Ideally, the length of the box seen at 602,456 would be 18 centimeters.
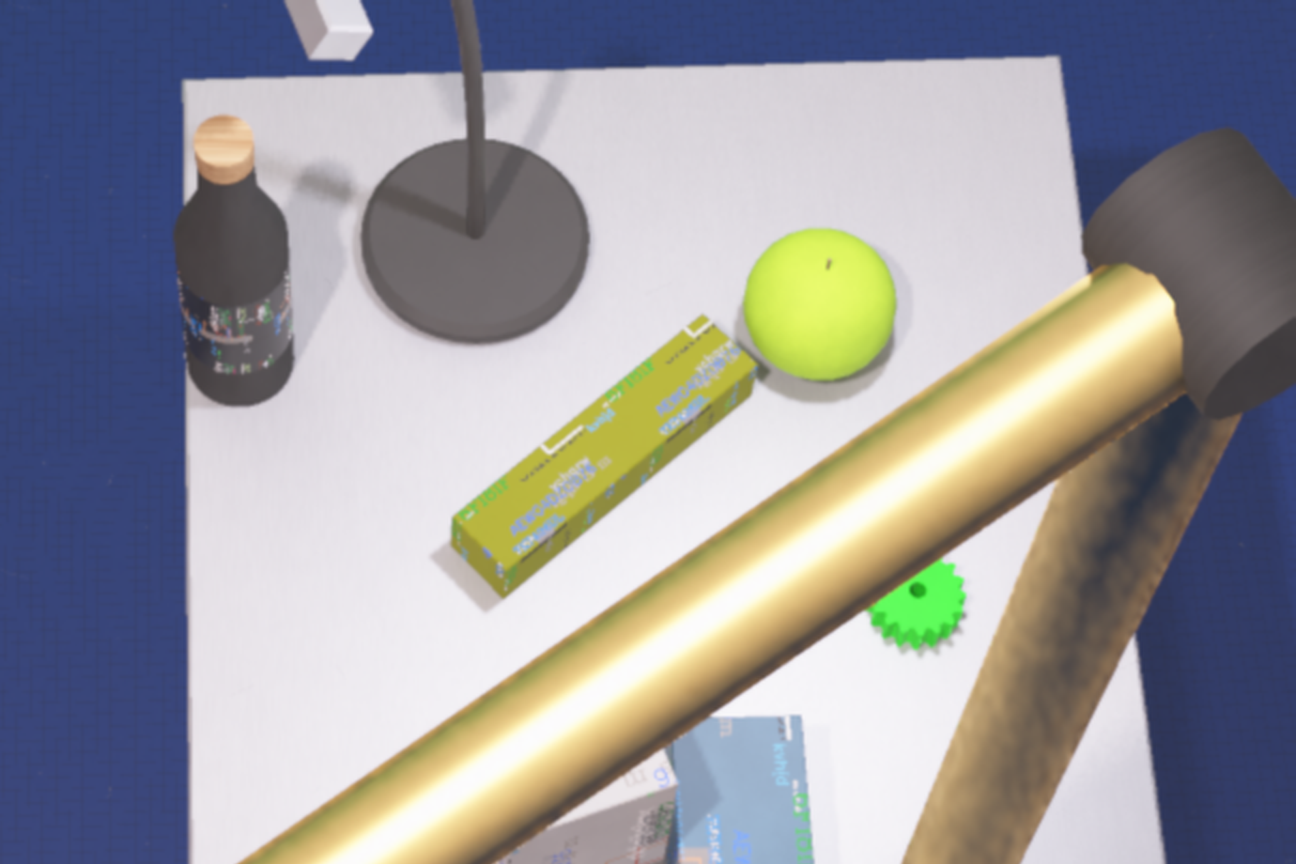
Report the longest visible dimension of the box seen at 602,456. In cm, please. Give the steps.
Distance ≈ 195.8 cm
Edge pixels: (471, 563), (737, 344)
Size in the image = √((737 - 471)² + (563 - 344)²) = 345 px
Focal length ≈ 3640 px
True size = distance × size in the image / focal length = 195.8 × 345 / 3640 = 18.6 cm
